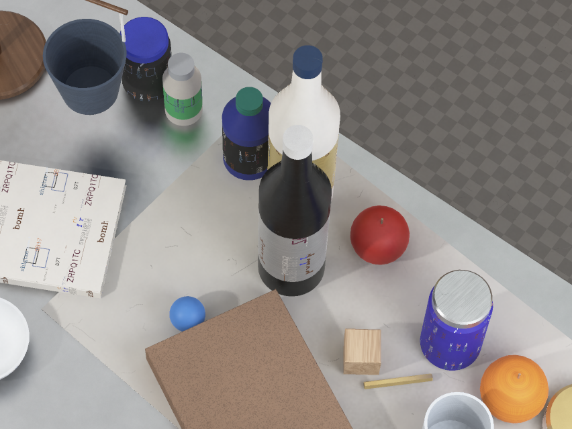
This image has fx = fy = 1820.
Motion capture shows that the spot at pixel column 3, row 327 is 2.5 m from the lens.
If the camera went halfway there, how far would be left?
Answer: That would be 1.25 m.
